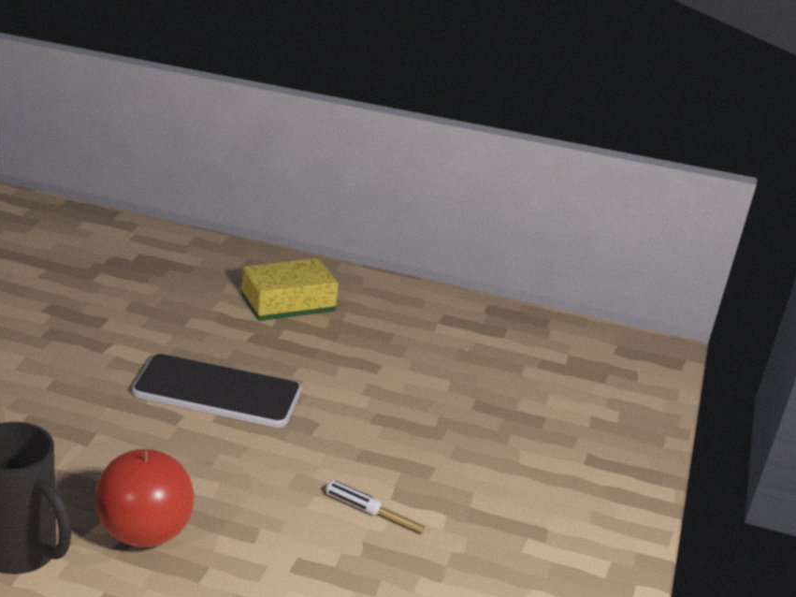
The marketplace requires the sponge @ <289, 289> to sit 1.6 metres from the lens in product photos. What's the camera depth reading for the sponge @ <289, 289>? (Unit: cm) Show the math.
Real size: about 10.7 cm
Edges: (241, 295), (338, 283)
Size in the image = sqrt((338 - 241)^2 + (295 - 283)^2) = 98 px
Focal length: about 1310 px
Depth = focal length * real size / size in the image = 1310 * 10.7 / 98 = 143.0 cm
